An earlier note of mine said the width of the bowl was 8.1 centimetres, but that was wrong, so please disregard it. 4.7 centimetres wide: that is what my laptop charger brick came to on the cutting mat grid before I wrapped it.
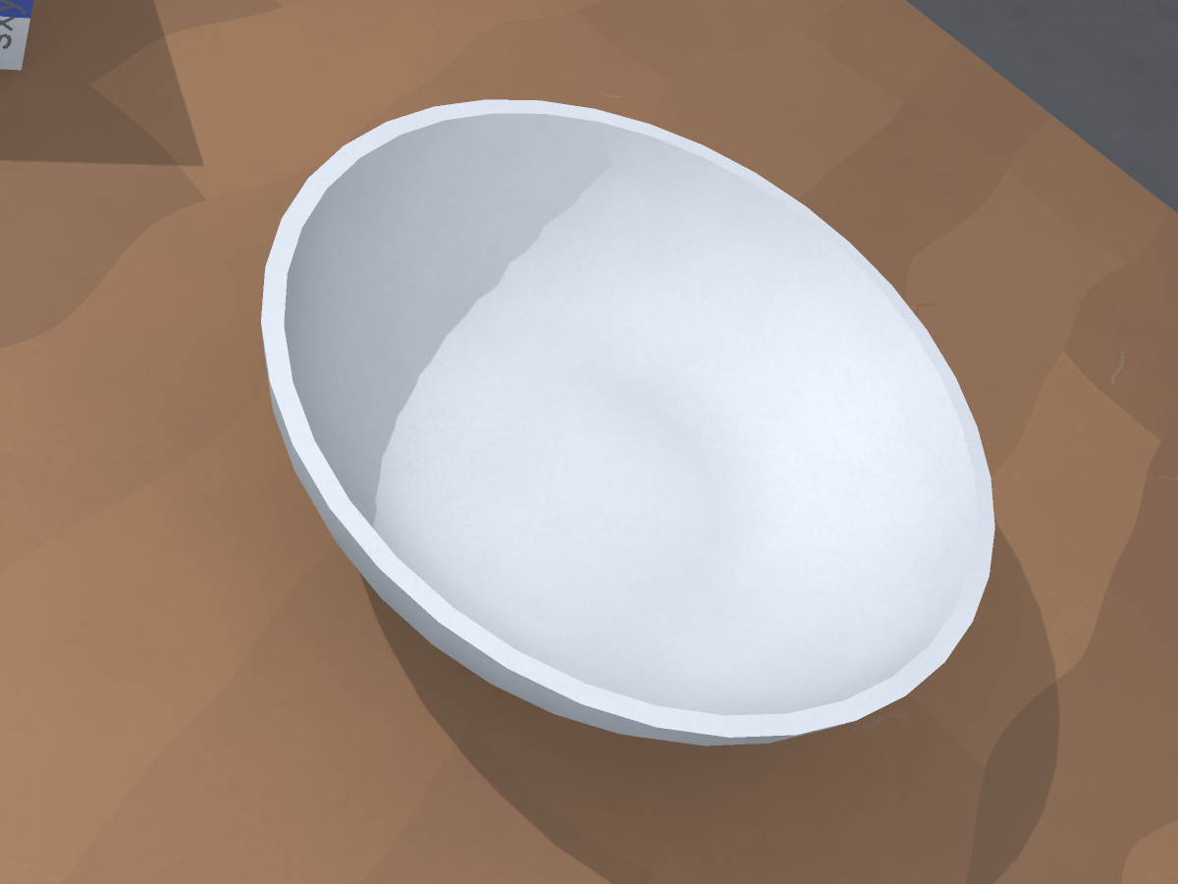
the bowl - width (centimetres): 11
